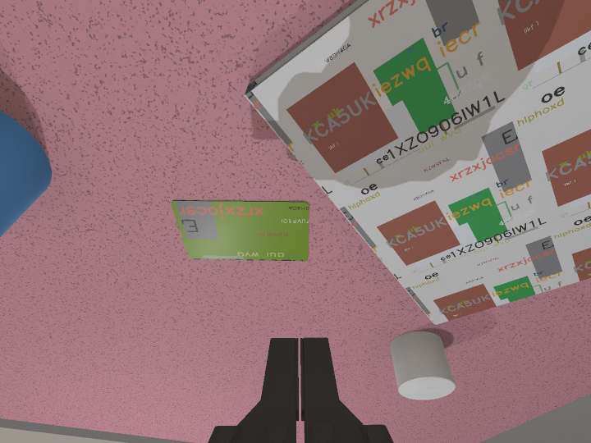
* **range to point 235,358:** 0.349 meters
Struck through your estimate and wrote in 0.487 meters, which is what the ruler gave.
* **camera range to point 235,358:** 0.487 meters
